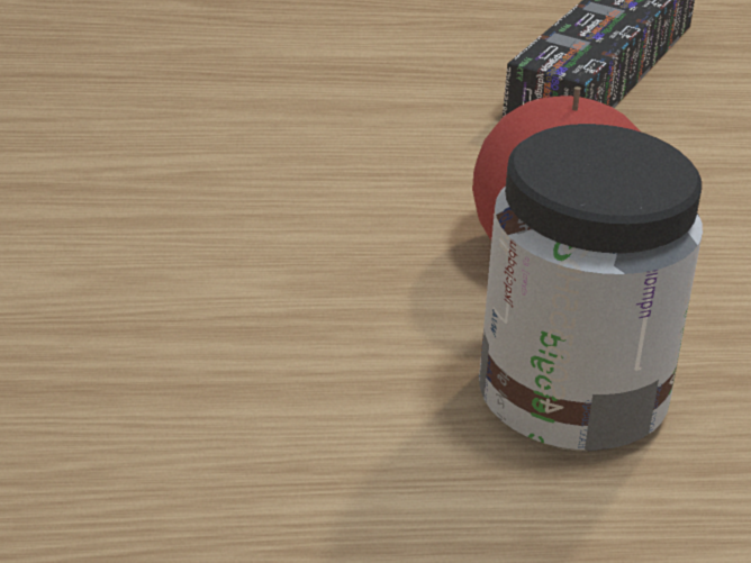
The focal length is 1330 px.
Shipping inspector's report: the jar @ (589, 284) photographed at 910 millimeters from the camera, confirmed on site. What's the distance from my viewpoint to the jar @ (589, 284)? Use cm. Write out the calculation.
Depth ≈ 91.0 cm (from the question)
Answer: 91.0 cm
